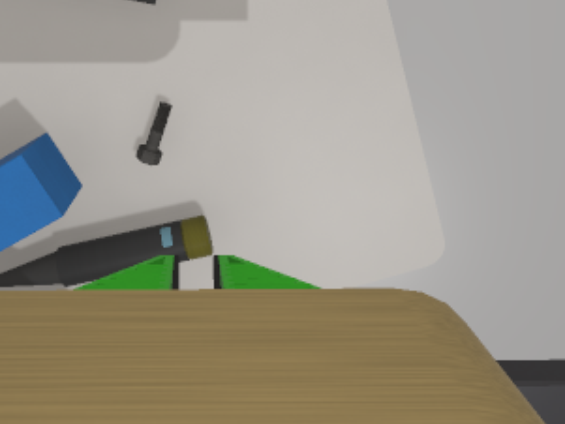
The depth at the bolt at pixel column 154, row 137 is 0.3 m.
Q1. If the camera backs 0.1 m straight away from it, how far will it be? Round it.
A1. 0.4 m

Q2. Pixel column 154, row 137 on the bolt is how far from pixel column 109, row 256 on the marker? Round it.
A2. 0.07 m

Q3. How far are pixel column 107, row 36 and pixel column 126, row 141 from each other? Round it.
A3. 0.06 m

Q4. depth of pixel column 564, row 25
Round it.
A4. 0.32 m

